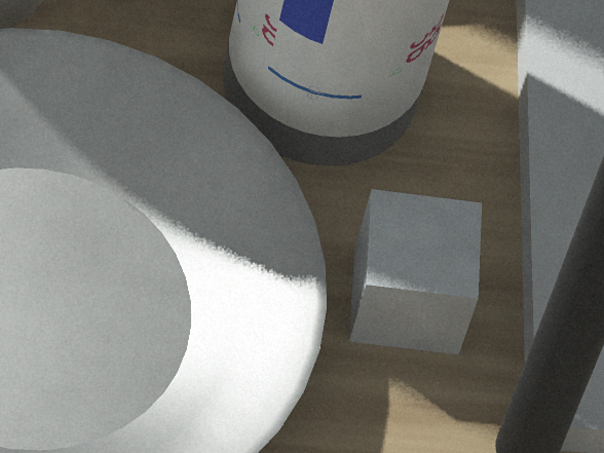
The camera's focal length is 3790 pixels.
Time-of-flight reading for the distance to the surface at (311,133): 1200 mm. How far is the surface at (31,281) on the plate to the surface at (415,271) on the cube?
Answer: 119 mm
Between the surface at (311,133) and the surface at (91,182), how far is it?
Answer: 71 mm
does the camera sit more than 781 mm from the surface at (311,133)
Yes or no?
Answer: yes
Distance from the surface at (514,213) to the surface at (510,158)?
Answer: 21 mm
